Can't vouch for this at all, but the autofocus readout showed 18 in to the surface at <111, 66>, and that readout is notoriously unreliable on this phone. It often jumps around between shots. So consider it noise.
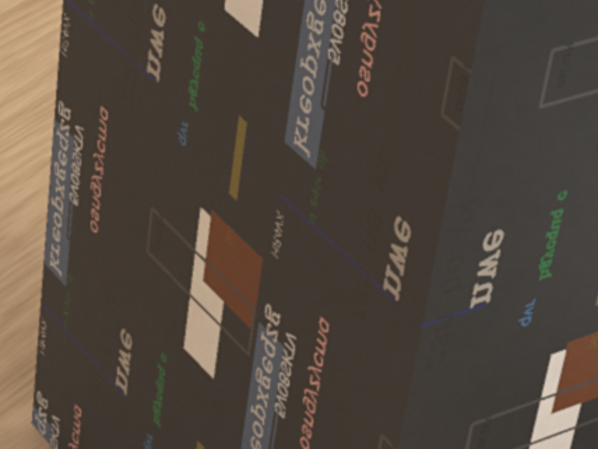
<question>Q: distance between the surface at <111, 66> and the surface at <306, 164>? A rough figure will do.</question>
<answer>around 2 in</answer>
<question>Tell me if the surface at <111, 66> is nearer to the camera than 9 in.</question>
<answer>no</answer>
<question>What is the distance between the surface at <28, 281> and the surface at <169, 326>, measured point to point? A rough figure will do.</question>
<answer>around 4 in</answer>
